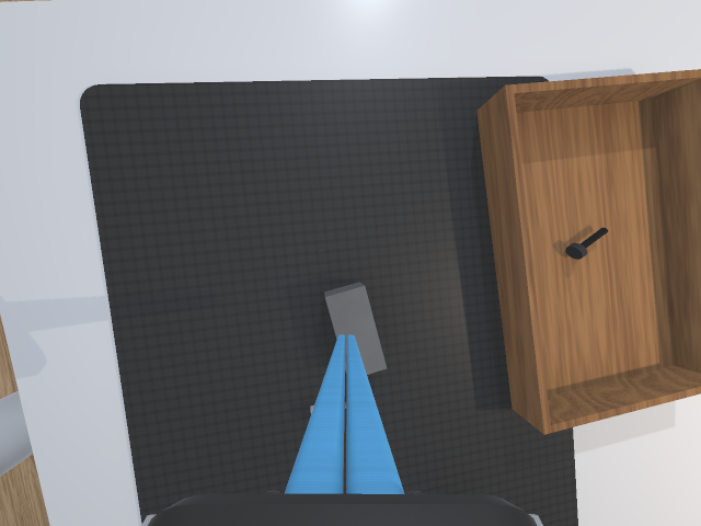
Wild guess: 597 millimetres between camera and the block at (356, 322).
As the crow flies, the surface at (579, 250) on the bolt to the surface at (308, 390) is 264 millimetres.
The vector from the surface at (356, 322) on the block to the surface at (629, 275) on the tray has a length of 271 millimetres.
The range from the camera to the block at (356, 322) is 194 millimetres.
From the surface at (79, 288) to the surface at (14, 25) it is 191 millimetres.
